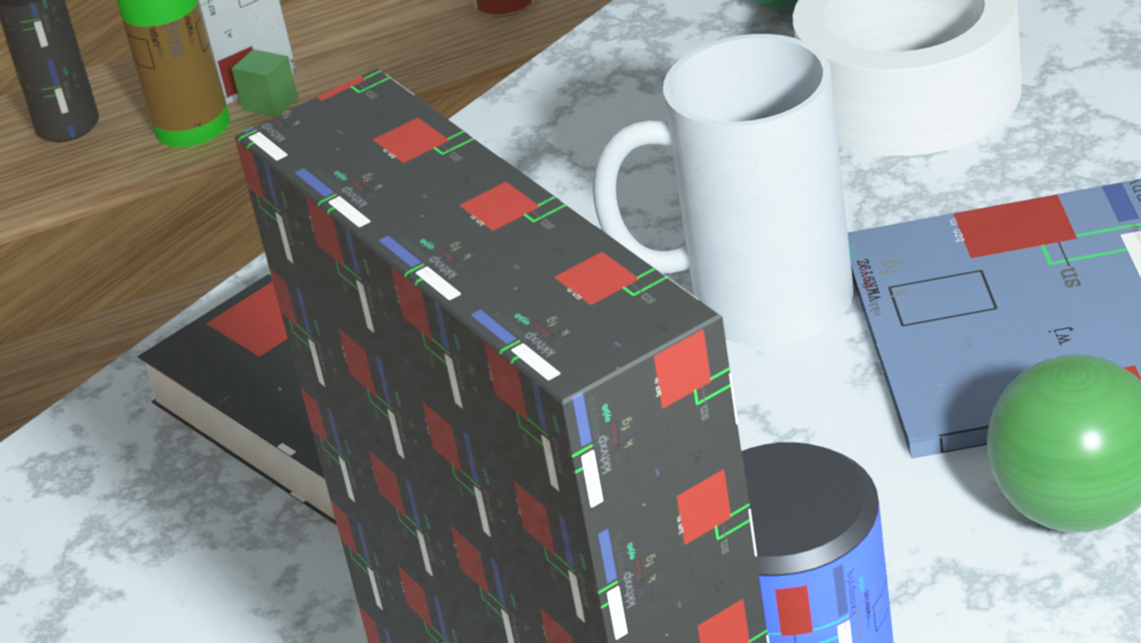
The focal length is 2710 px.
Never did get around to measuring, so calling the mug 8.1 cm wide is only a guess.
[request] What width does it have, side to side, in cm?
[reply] About 10.6 cm
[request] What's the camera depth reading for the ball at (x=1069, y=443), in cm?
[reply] About 100.6 cm
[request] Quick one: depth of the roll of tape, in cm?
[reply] About 124.5 cm
